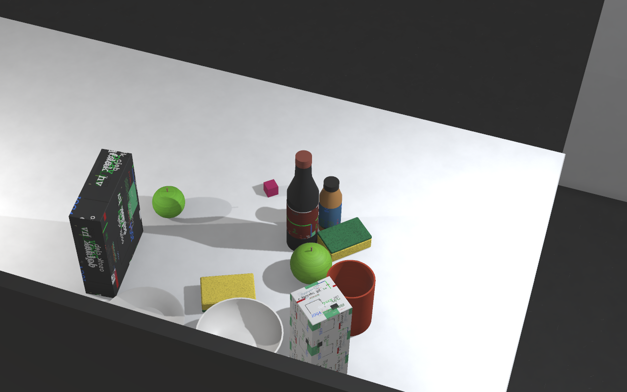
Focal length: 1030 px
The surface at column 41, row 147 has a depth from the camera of 217 centimeters.
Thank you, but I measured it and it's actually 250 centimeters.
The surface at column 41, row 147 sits 250 centimeters from the camera.
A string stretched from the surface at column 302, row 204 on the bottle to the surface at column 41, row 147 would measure 72 centimeters.
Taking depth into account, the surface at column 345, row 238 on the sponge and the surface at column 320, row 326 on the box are 43 centimeters apart.
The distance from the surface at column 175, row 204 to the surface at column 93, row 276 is 26 centimeters.
